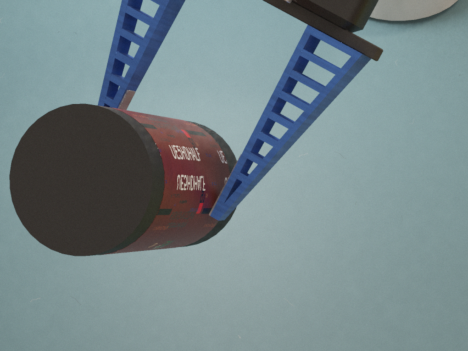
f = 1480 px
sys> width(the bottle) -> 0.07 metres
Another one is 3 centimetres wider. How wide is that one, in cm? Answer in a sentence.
That comes to 10 centimetres.

